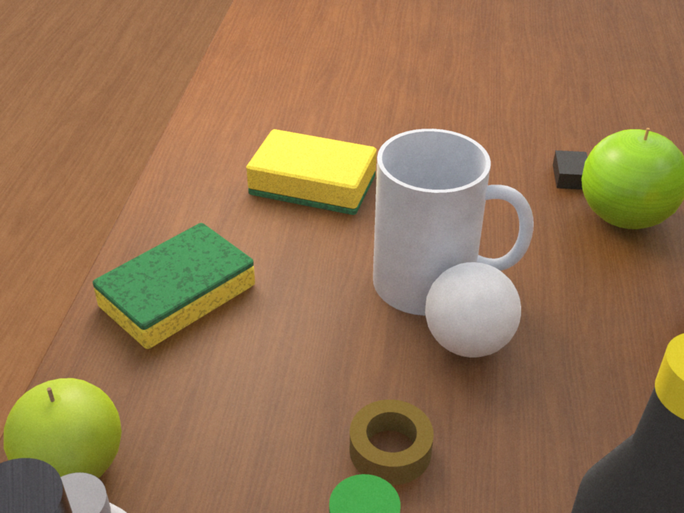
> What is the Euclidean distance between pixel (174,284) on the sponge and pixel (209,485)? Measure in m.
0.165
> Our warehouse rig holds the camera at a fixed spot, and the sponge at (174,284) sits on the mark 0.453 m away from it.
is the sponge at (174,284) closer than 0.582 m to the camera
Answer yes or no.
yes
